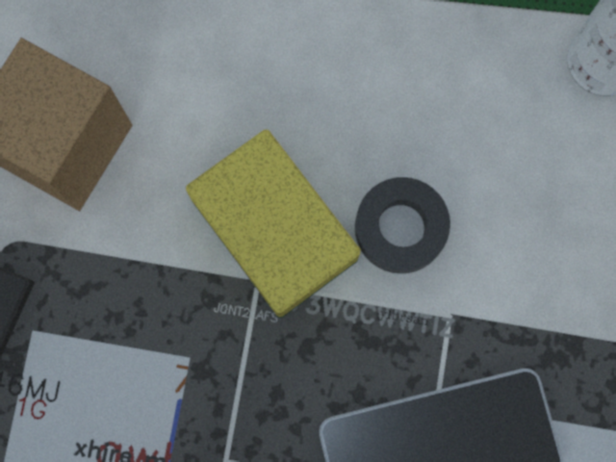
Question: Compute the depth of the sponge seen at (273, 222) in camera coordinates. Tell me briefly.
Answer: 69.1 cm from the camera.

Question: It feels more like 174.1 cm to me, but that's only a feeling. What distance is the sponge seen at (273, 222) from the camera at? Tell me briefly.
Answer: Estimated at 69.1 cm.

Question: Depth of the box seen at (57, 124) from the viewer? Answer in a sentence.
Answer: It's 64.7 cm away.

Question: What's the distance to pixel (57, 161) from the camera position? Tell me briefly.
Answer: Estimated at 64.3 cm.

